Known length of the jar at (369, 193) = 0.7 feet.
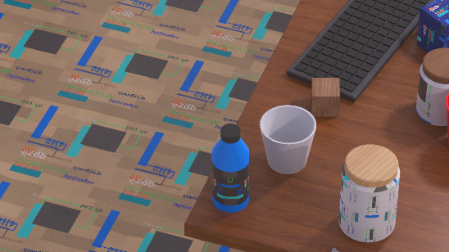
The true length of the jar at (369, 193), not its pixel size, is 0.7 feet.
